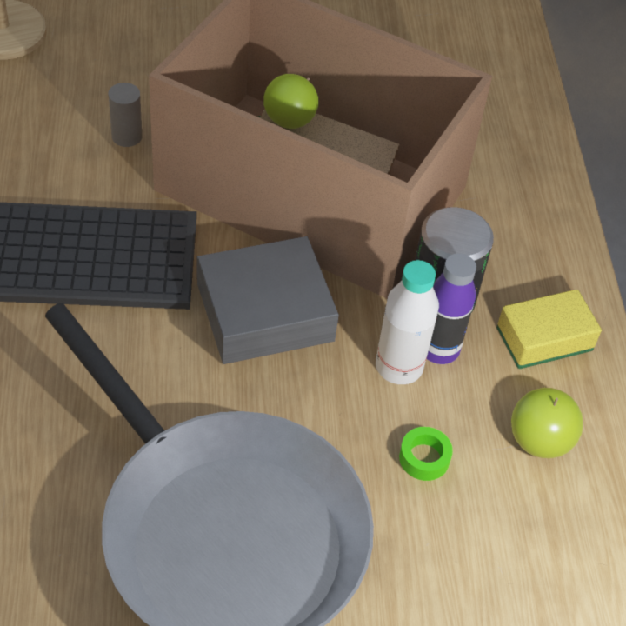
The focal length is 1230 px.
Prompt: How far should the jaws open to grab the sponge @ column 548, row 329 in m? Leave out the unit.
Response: 0.067

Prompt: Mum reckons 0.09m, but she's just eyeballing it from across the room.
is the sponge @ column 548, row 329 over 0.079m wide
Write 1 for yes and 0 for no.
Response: 0

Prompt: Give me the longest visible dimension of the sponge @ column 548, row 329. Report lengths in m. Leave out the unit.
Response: 0.098

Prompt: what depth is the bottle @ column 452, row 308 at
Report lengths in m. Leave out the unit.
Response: 1.2

